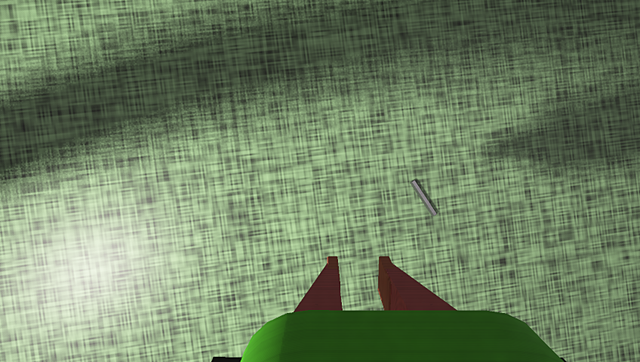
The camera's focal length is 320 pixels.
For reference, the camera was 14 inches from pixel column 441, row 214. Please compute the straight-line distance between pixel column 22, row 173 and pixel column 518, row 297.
21.4 inches
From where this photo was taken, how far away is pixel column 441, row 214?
14 inches
